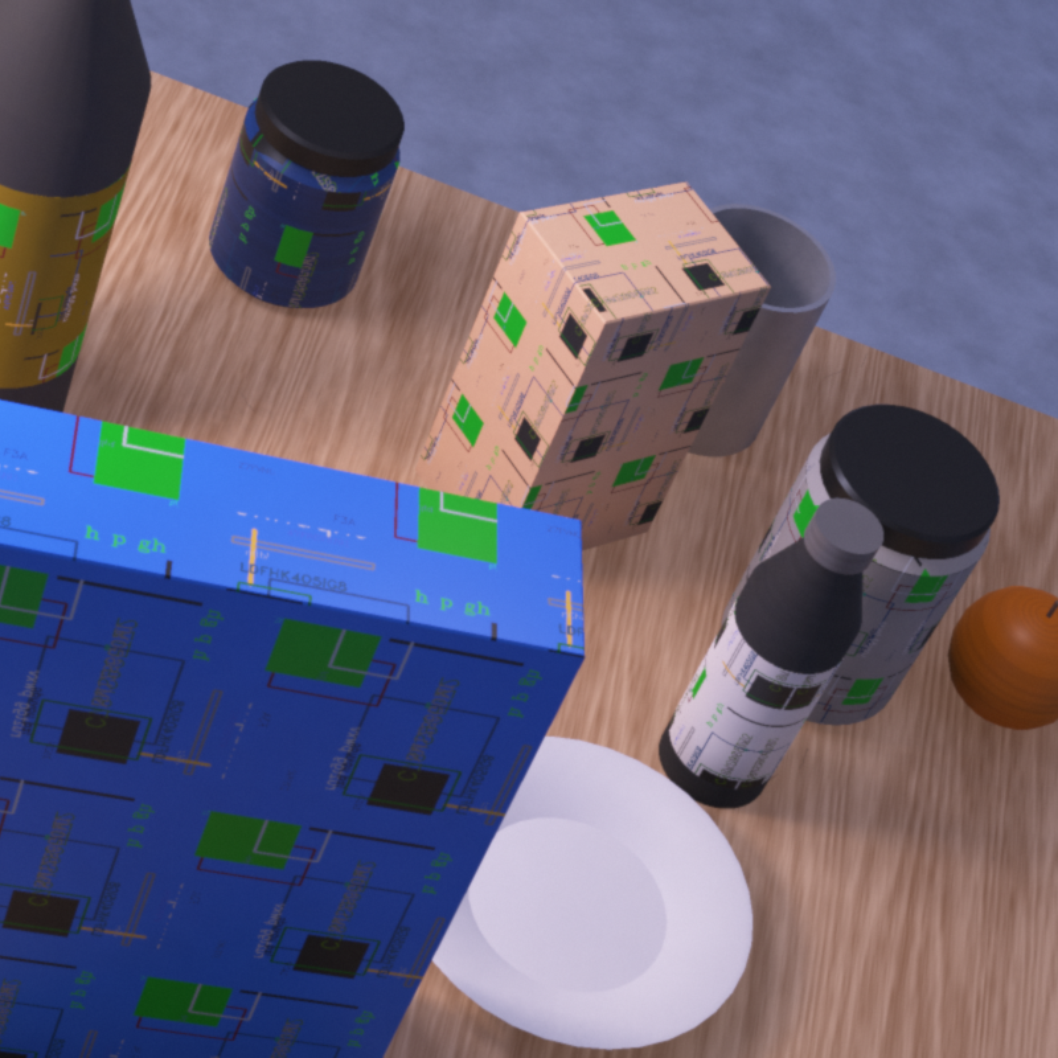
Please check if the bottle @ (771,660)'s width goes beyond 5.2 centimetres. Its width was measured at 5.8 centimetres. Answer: yes
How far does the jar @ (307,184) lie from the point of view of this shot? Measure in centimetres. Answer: approx. 142.3 centimetres
